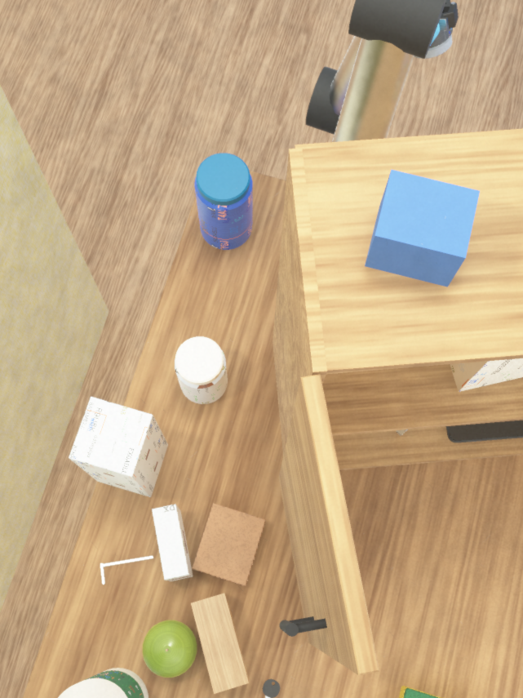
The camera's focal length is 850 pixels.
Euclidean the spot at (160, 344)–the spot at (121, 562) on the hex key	285 millimeters
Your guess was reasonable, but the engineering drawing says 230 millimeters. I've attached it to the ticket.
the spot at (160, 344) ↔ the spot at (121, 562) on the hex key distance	230 millimeters
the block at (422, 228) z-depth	467 millimeters
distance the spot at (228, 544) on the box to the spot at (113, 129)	1239 millimeters
